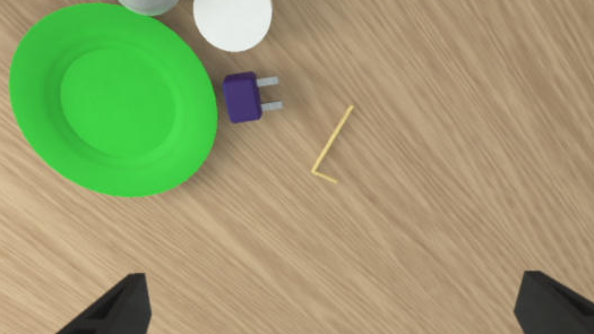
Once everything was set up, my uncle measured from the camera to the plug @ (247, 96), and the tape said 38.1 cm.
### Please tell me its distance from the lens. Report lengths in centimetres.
38.1 cm

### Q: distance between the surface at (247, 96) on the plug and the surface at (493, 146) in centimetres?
23.7 cm

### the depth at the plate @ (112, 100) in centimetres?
40 cm

